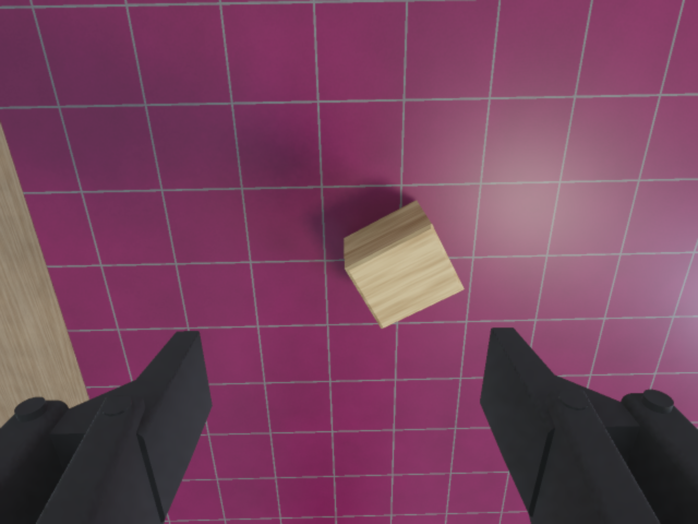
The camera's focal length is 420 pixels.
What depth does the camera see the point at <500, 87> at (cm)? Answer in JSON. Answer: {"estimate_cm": 18.1}
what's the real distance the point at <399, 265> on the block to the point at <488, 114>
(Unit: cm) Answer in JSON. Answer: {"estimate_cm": 7.9}
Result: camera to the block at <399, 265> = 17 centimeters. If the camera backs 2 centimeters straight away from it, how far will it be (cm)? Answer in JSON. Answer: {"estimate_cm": 19}
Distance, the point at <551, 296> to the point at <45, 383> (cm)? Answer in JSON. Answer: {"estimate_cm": 141.3}
